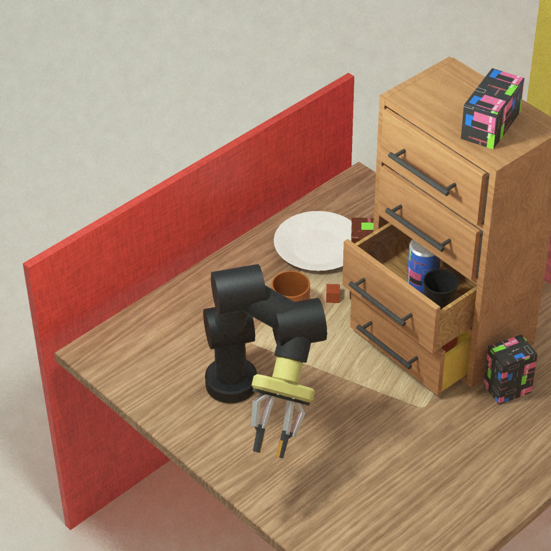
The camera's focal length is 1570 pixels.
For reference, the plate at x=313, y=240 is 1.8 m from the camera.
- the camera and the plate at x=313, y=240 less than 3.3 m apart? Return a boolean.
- True
